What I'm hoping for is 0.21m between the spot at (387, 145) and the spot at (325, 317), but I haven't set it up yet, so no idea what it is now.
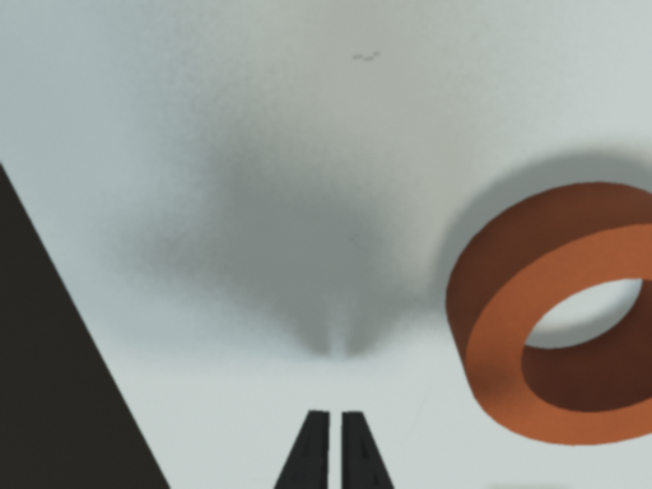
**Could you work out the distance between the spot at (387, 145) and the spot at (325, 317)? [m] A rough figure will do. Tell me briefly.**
Roughly 0.04m in a straight line.

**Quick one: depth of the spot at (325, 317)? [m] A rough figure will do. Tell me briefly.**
Roughly 0.1m.

